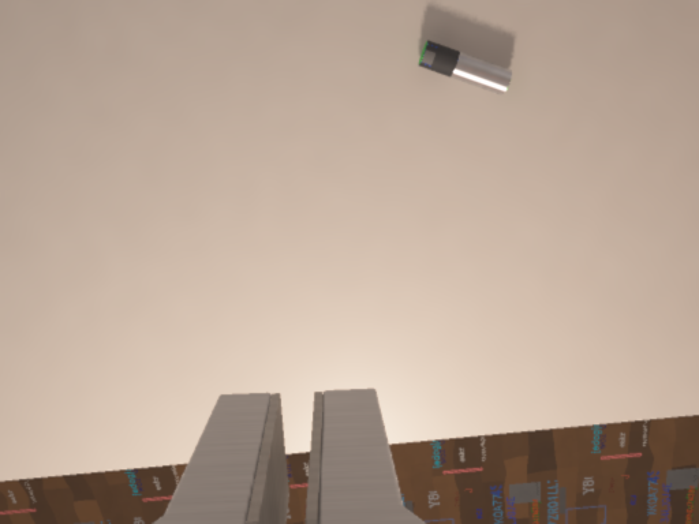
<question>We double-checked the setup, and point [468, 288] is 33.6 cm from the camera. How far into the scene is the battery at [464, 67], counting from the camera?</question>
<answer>about 28.2 cm</answer>
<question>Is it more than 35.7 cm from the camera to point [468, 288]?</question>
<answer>no</answer>
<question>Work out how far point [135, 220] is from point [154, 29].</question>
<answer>about 10.2 cm</answer>
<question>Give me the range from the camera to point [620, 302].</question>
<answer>about 33.7 cm</answer>
